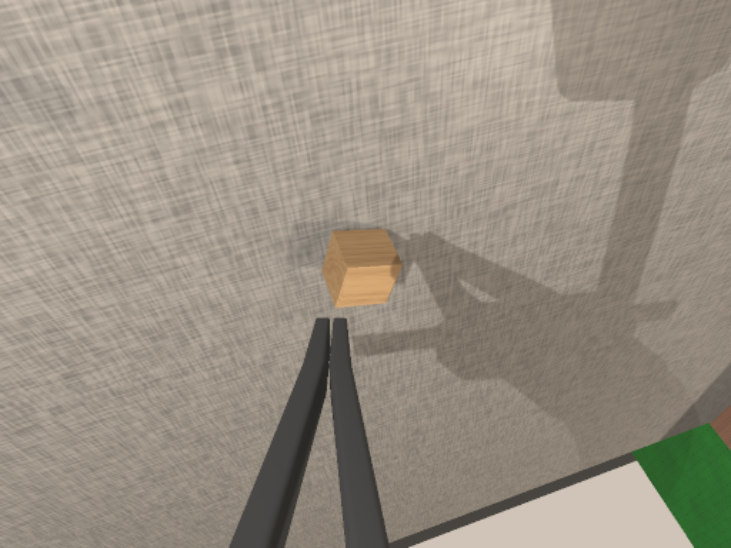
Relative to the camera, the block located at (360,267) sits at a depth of 9.4 inches.
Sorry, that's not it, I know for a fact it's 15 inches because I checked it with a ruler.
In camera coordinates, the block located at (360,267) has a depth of 15 inches.
